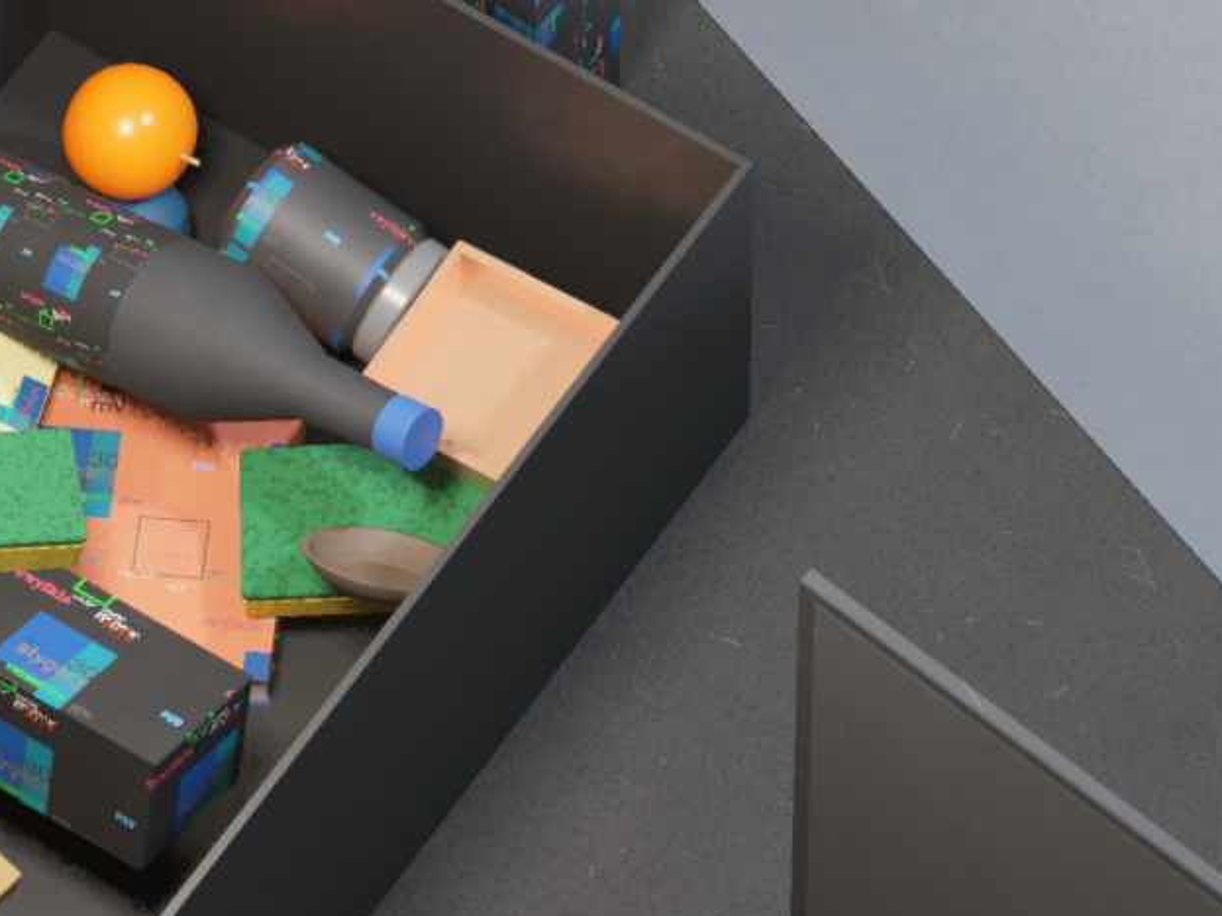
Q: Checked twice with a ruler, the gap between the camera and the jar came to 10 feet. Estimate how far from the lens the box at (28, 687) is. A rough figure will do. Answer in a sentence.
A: The camera sees the box at (28, 687) at a depth of 10 feet.
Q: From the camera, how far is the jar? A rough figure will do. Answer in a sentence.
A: Relative to the camera, the jar sits at a depth of 10 feet.
